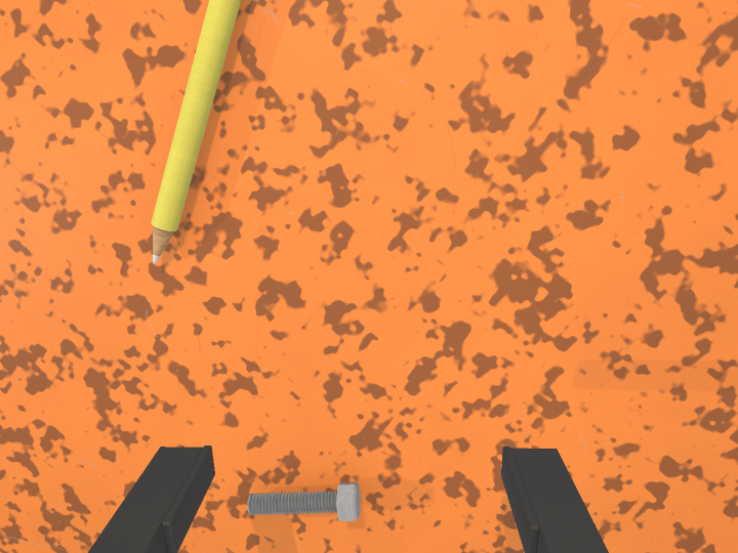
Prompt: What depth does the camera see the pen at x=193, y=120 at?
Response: 16.5 cm

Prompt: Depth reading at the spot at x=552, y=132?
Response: 16.3 cm

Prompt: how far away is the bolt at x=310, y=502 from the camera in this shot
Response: 19.5 cm

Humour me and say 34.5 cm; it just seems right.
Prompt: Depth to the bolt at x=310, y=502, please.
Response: 19.5 cm

